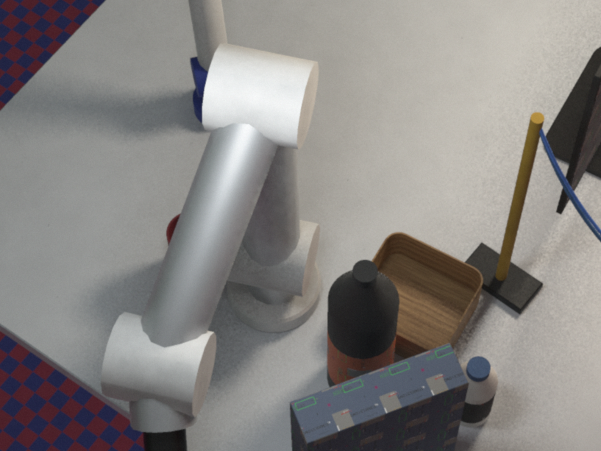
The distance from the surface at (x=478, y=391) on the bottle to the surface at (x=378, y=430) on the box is 0.2m.
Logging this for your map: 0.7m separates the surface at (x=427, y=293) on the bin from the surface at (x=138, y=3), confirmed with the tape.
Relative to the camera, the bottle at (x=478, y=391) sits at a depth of 2m.
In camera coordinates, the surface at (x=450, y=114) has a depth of 2.4m.
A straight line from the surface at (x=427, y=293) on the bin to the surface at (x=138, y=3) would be 0.7m long.
